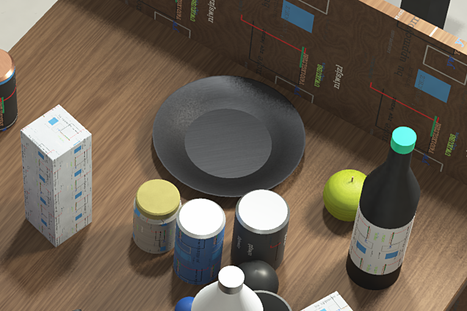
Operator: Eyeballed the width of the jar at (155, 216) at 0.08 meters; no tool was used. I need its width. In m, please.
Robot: 0.06
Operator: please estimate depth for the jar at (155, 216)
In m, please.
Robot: 2.36
